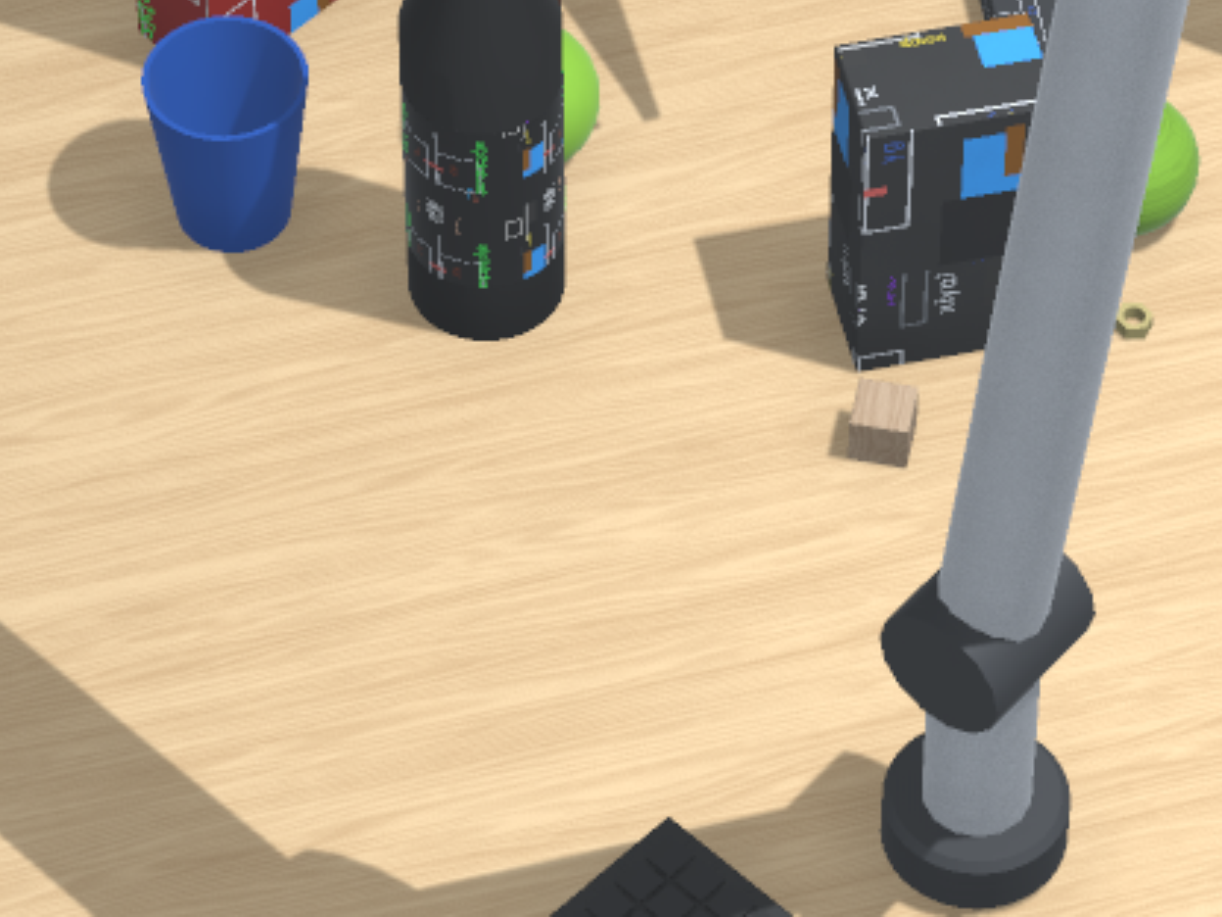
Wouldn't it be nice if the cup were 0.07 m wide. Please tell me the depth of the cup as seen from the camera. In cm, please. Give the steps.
Physical size: about 7.0 cm
Edge pixels: (154, 133), (301, 133)
Size in pixels = 301 - 154 = 147 px
Focal length: about 6780 px
Distance from the camera = focal length * physical size / size in pixels = 6780 * 7.0 / 147 = 322.9 cm
